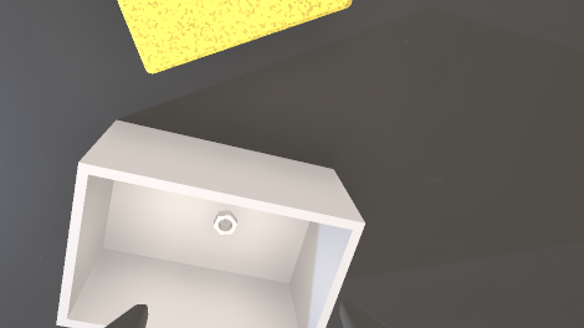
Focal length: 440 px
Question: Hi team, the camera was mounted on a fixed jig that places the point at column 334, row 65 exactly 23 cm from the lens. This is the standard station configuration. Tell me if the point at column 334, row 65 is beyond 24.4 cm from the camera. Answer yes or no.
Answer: no

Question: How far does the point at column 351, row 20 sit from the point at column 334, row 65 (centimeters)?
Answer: 2.3 cm

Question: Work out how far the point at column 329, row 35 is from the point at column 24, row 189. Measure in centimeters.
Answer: 18.4 cm

